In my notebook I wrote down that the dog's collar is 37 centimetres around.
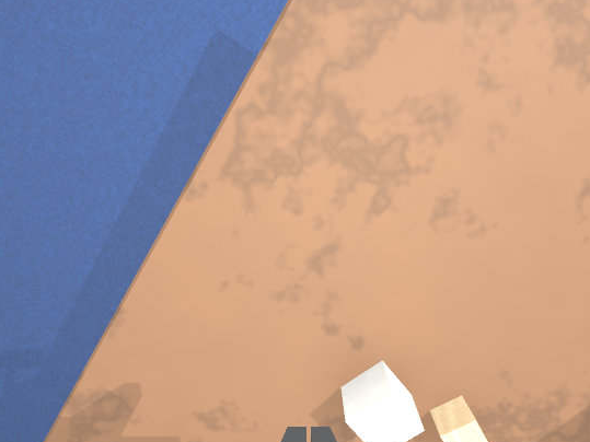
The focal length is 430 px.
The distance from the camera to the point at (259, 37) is 105.6 centimetres.
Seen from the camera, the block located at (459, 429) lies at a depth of 24.7 centimetres.
